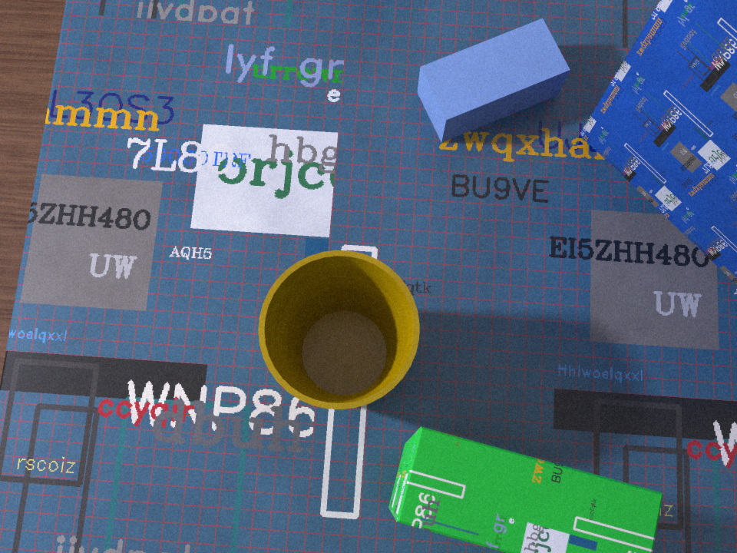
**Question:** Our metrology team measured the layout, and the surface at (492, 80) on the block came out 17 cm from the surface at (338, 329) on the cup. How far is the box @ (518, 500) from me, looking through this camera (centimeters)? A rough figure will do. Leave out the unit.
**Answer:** 31

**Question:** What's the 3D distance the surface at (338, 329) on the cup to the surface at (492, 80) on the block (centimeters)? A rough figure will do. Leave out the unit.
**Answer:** 17

